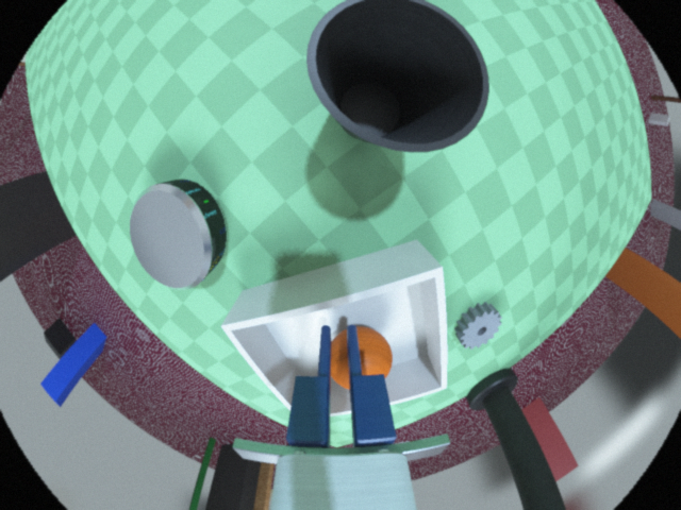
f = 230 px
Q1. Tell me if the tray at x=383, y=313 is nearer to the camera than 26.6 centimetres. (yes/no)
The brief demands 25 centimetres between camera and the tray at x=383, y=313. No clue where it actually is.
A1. Yes

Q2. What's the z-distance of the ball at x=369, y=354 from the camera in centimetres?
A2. Approx. 16.1 centimetres

